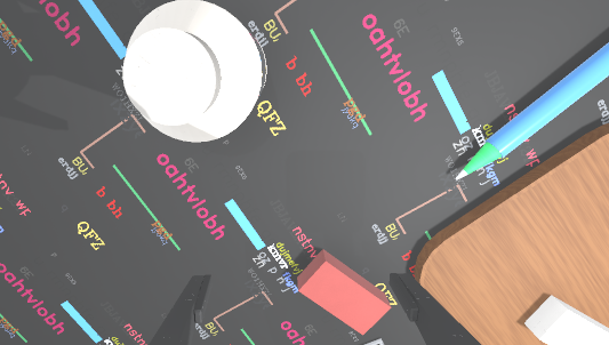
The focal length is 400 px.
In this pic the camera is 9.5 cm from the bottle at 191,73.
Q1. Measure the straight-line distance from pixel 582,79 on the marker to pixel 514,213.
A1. 6.5 cm.

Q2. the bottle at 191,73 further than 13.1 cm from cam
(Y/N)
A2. N.

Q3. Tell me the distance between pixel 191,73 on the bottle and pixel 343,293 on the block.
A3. 14.4 cm.

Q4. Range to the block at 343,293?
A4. 20.1 cm.

